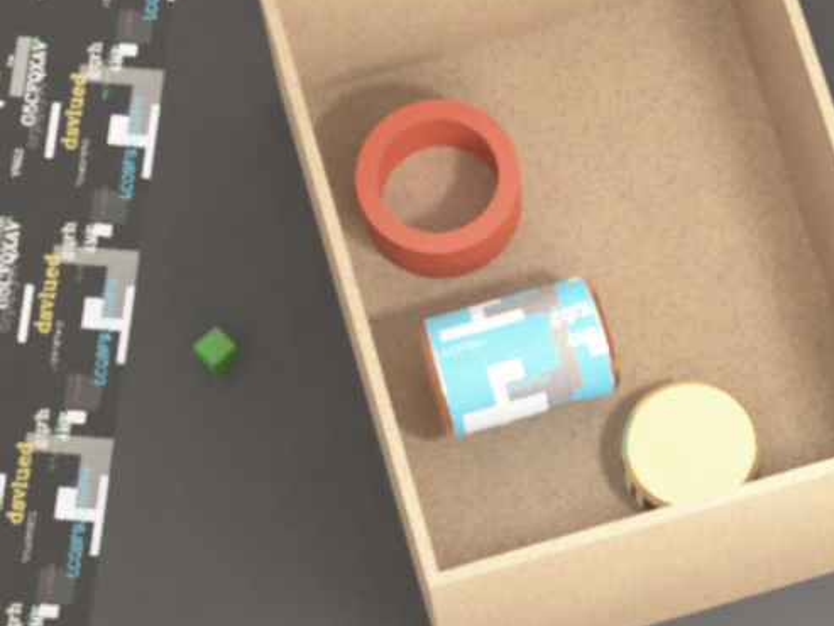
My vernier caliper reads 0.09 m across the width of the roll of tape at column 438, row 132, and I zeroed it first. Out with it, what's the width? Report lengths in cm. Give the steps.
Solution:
True size = 9.0 cm (given)
Answer: 9.0 cm
